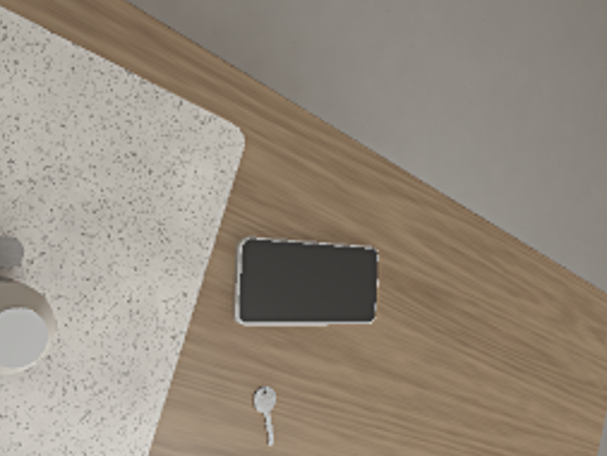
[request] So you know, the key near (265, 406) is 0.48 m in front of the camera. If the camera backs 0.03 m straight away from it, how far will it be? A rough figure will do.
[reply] 0.51 m
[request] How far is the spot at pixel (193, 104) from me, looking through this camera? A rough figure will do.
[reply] 0.45 m
